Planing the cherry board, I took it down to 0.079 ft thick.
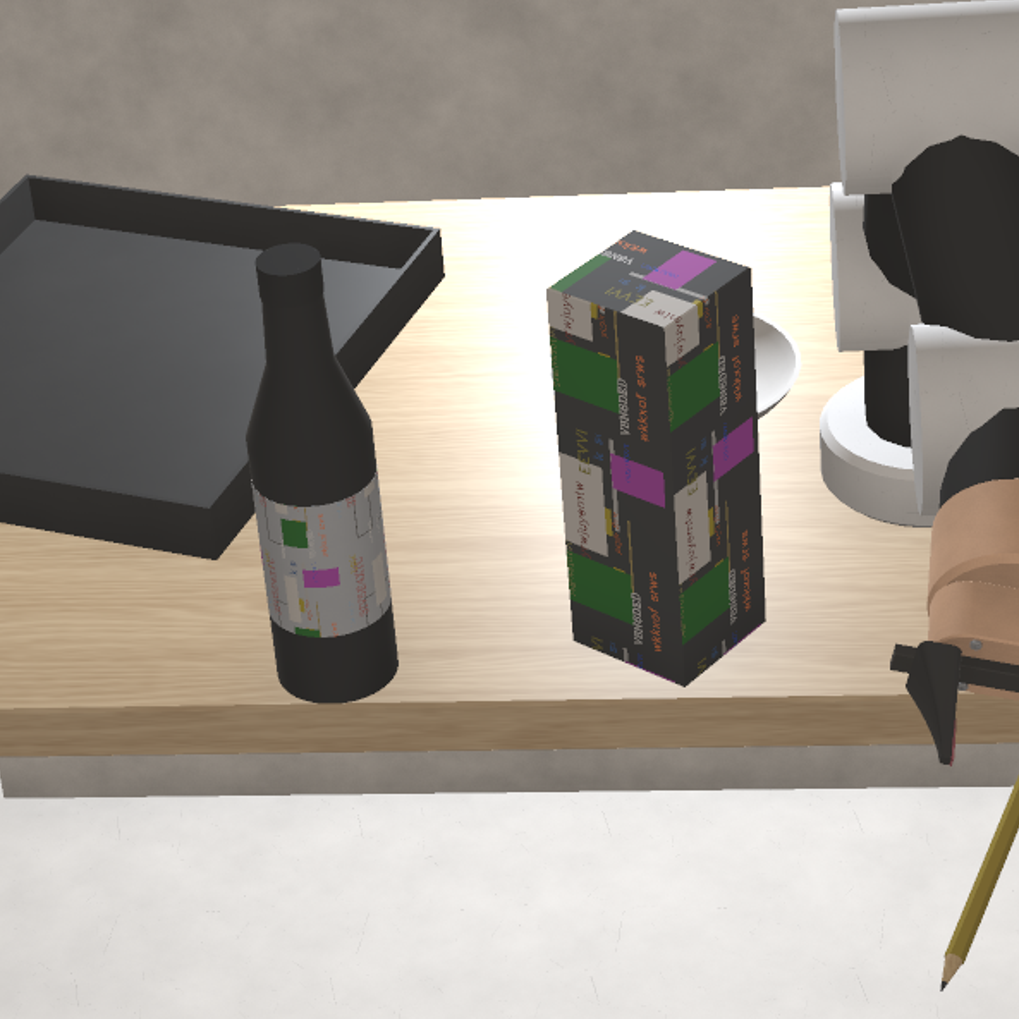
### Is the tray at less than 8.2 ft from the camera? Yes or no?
Yes

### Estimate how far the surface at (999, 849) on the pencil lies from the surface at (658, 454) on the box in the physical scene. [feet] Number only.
1

